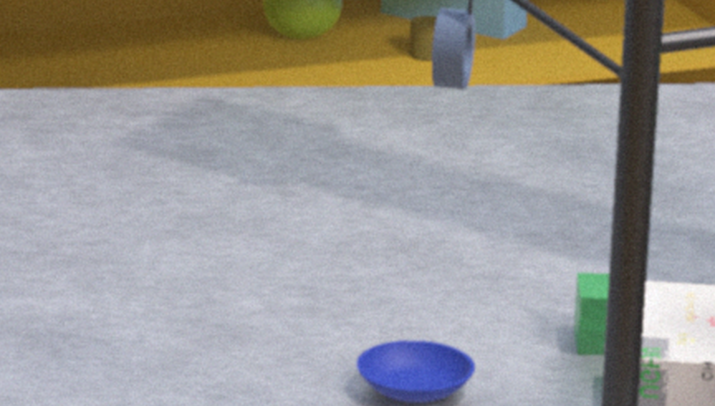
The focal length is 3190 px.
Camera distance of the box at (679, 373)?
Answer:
2.08 m.
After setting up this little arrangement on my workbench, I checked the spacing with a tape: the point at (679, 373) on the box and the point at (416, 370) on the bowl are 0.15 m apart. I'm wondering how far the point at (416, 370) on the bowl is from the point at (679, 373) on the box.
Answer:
It's 0.15 m, as stated.
